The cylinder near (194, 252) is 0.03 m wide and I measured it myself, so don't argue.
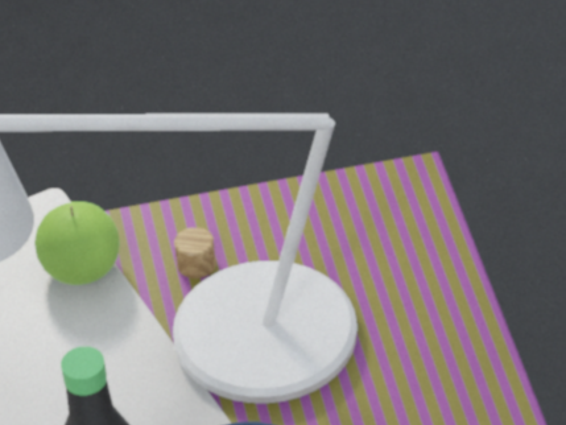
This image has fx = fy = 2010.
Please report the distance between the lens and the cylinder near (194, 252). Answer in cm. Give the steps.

Actual size ≈ 3.0 cm, as given
Edges: (175, 255), (214, 250)
Size in pixels = √((214 - 175)² + (255 - 250)²) = 39 px
Distance = focal length · actual size / size in pixels = 2010 · 3.0 / 39 = 154.6 cm
